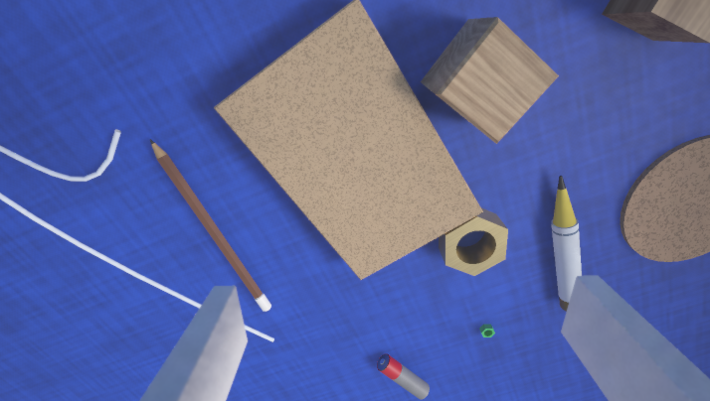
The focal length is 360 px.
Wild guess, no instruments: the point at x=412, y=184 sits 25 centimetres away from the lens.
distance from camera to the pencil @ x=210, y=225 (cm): 22.9
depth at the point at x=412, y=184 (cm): 20.1
